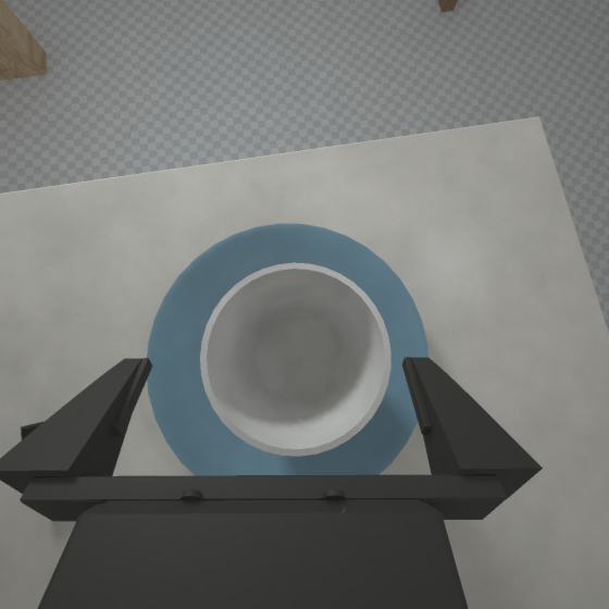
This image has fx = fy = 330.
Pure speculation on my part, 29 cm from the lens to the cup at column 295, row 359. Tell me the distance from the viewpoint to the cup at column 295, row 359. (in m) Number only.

0.227

